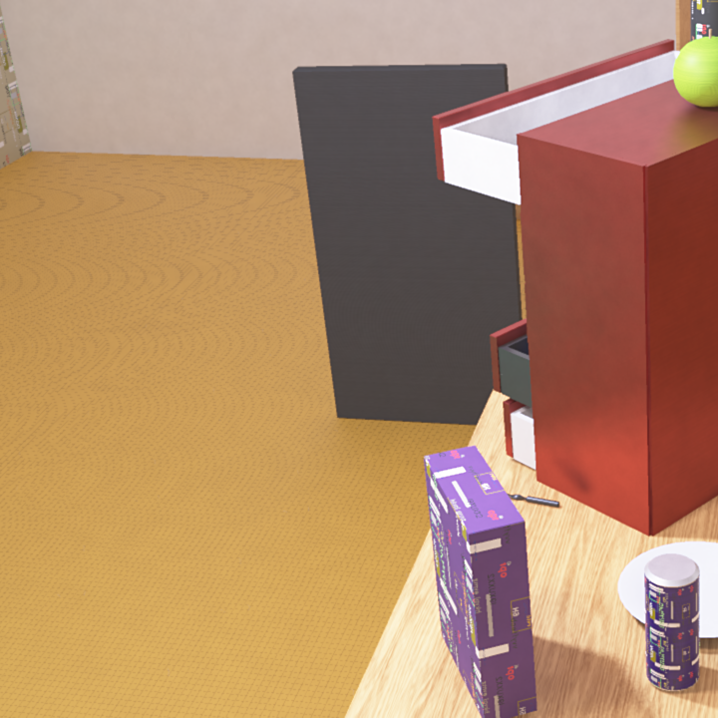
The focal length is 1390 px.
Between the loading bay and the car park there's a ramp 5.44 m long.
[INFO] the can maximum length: 0.14 m
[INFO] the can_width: 0.05 m
